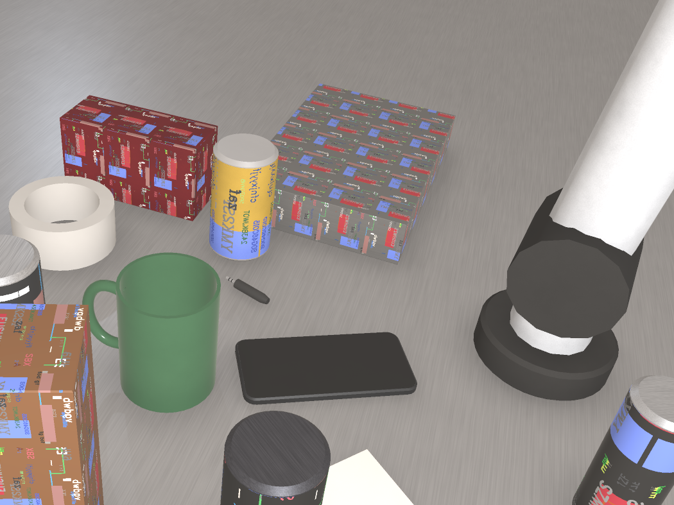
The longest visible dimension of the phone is 6 inches.
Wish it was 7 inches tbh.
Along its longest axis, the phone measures 6 inches.
